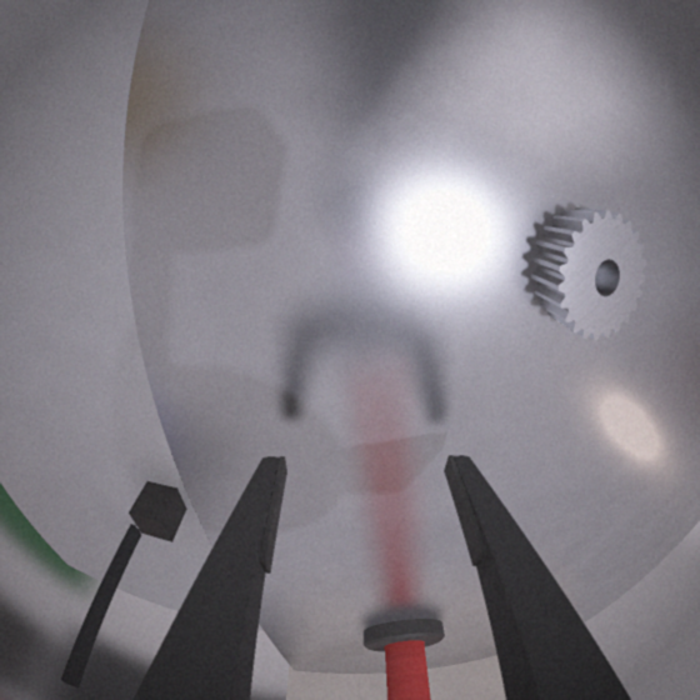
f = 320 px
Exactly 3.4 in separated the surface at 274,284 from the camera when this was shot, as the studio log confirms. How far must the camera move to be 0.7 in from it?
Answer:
2.7 in.
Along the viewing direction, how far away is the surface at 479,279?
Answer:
3.4 in.
